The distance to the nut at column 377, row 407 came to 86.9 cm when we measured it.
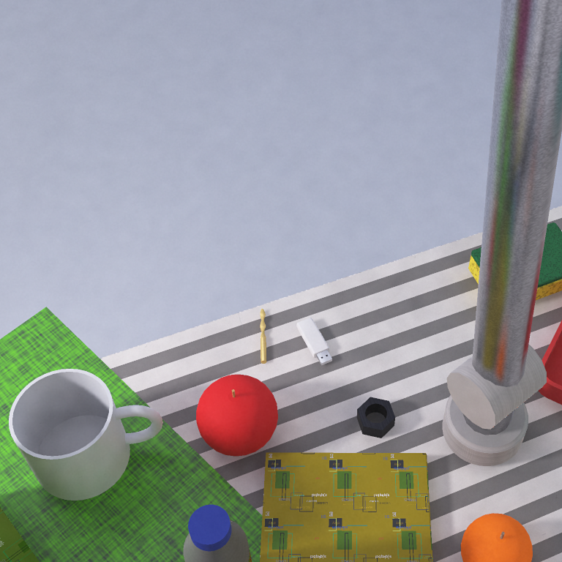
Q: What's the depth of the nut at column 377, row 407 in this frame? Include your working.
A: Distance from the camera ≈ 86.9 cm, as given
There's nothing to calculate: the depth is 86.9 cm.
